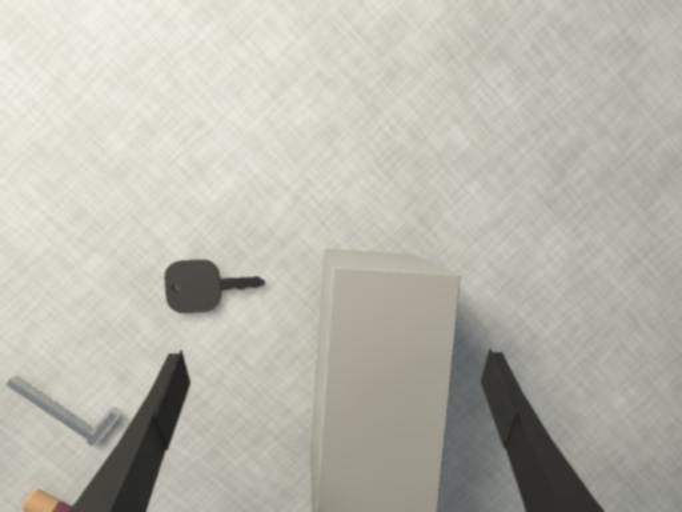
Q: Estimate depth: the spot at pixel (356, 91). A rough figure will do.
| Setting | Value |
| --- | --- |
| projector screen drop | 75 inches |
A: 8 inches
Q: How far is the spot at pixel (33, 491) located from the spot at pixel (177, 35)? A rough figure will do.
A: 9 inches
